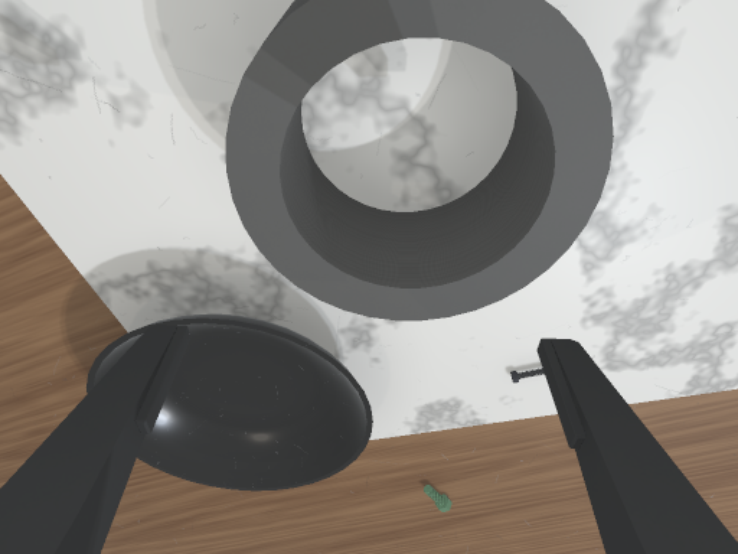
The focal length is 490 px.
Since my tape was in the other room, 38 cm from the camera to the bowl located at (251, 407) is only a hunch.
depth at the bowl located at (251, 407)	27.5 cm
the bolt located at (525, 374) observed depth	25.4 cm
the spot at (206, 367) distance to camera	25.5 cm
